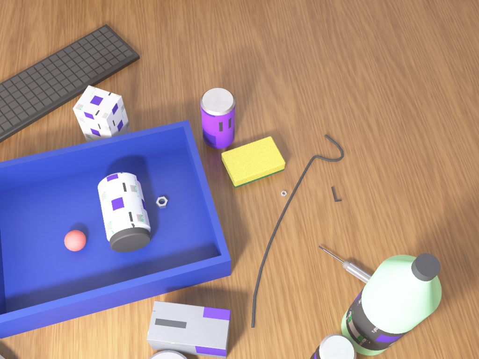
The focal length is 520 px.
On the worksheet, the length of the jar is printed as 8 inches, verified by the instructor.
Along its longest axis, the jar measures 8 inches.
